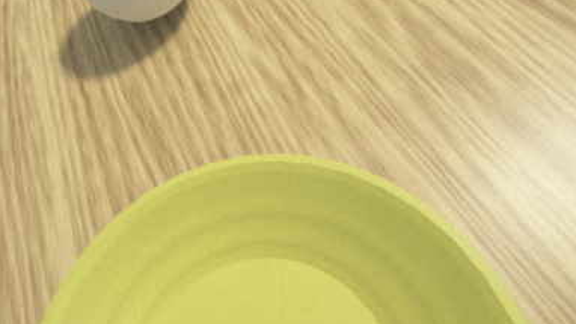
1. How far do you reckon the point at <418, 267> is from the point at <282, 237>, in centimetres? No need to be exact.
In the real scene, the point at <418, 267> and the point at <282, 237> are separated by 4 centimeters, point to point.
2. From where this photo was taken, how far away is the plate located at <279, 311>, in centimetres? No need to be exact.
The z-distance from the camera to the plate located at <279, 311> is 15 centimeters.
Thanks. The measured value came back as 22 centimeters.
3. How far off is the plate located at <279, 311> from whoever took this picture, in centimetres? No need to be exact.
Measured from the camera, the plate located at <279, 311> is 22 centimeters away.
